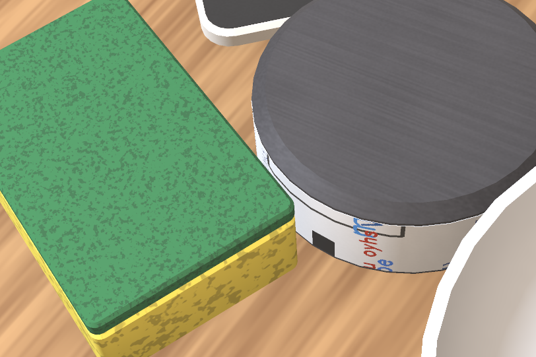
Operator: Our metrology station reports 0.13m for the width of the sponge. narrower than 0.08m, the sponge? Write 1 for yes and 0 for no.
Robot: 0
